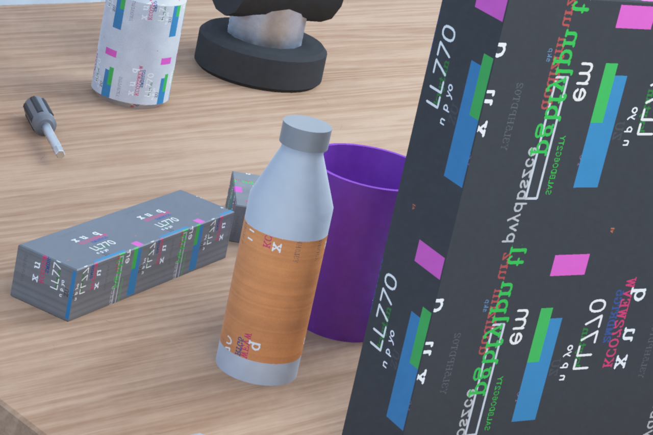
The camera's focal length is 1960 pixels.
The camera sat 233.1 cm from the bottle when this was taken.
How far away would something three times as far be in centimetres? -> 699.3 cm.
